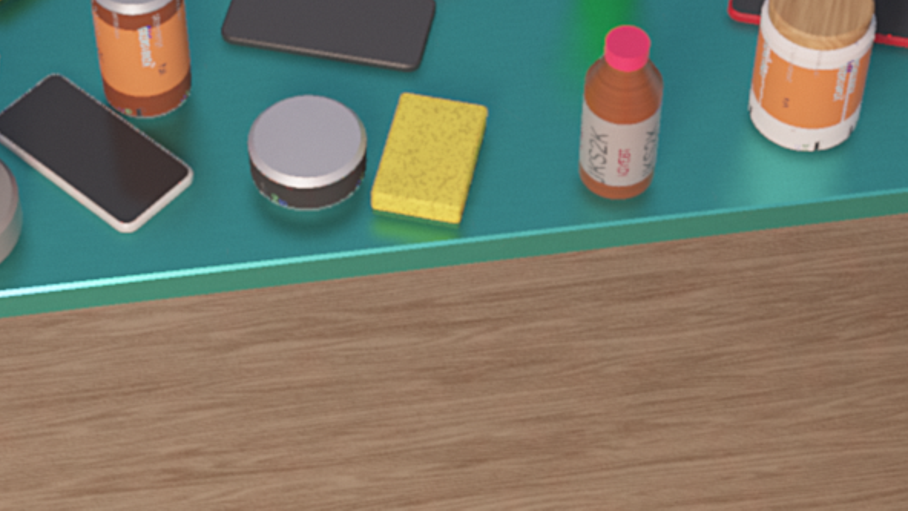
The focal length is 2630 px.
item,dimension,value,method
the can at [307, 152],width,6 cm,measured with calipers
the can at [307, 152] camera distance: 135 cm
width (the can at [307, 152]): 6 cm
